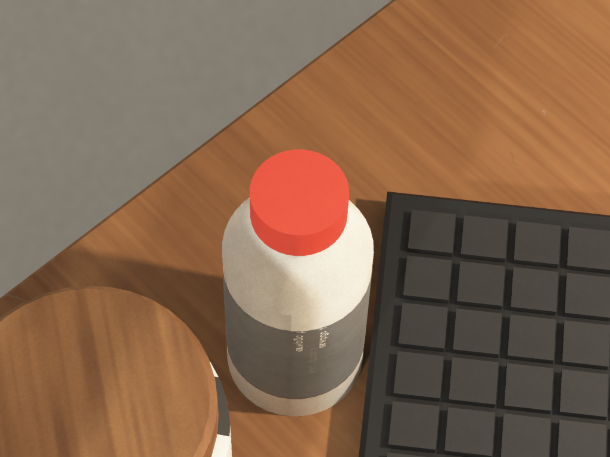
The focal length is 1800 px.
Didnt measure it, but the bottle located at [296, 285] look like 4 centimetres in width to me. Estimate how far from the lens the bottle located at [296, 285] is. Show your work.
True size ≈ 4.7 cm
Edges: (223, 282), (370, 282)
Apparent size = 370 - 223 = 147 px
Depth = focal length × true size / apparent size = 1800 × 4.7 / 147 = 57.6 cm
